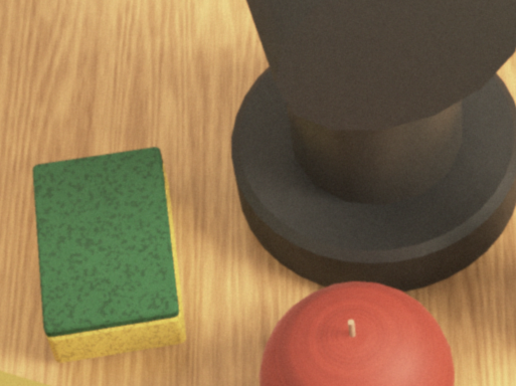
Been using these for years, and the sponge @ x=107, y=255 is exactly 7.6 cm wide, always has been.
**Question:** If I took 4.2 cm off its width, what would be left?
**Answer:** It works out to 3.4 cm.

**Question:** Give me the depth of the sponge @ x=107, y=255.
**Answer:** The sponge @ x=107, y=255 is at a depth of 111.5 cm.

